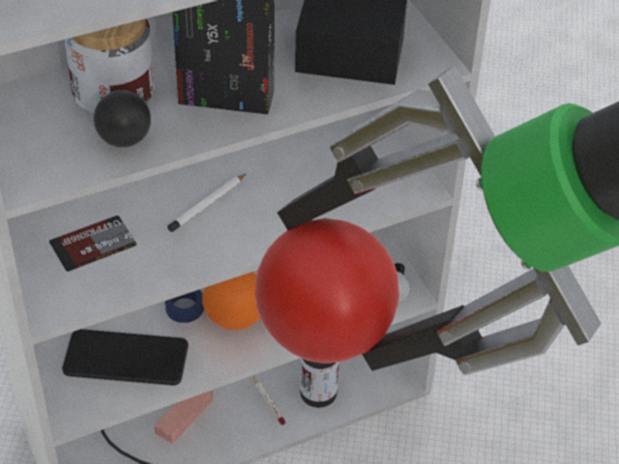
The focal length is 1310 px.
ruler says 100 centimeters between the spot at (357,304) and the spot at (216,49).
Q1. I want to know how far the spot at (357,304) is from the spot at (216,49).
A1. From what you told me, 100 centimeters.

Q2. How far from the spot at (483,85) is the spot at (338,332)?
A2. I get 223.6 centimeters.

